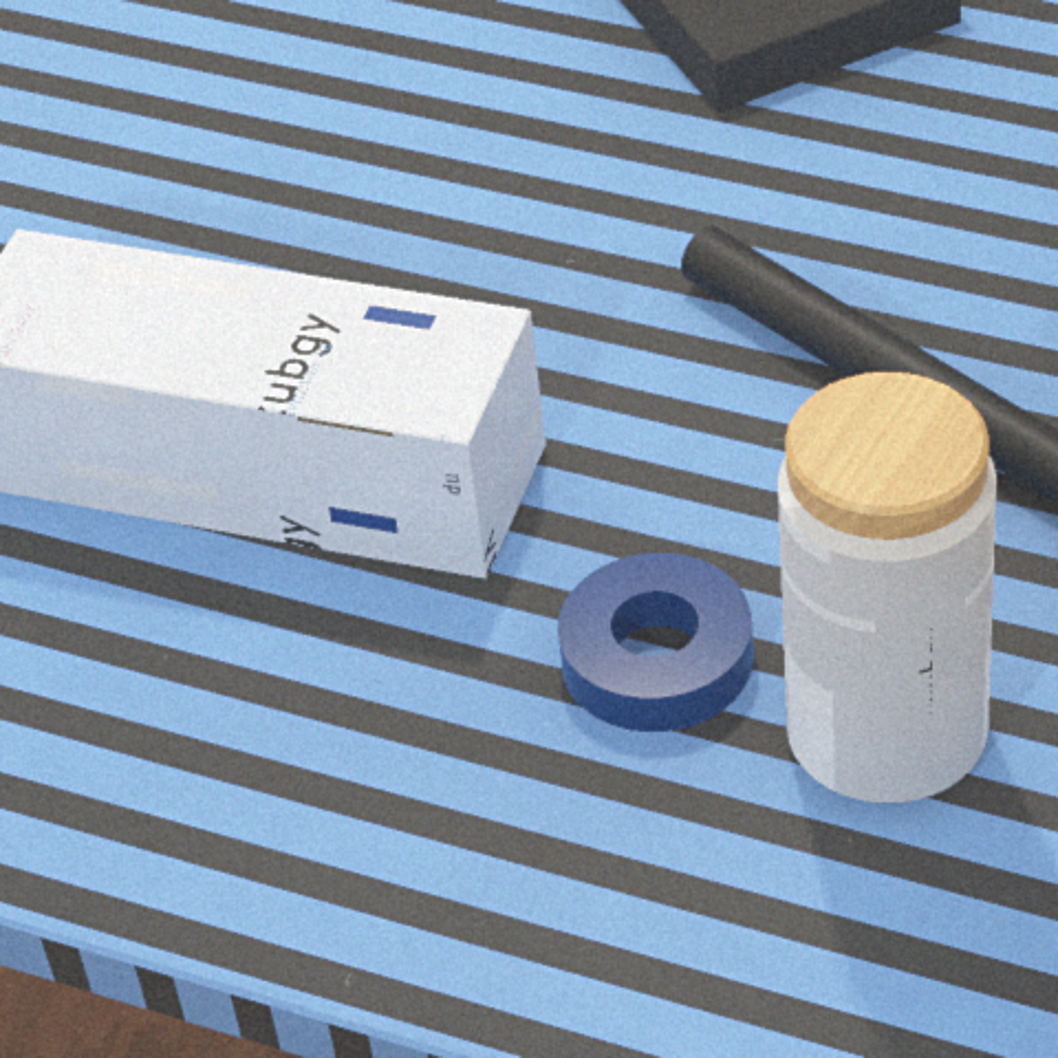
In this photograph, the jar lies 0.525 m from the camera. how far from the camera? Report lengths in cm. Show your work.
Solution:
Distance from the camera ≈ 52.5 cm, as given
So the depth is 52.5 cm.
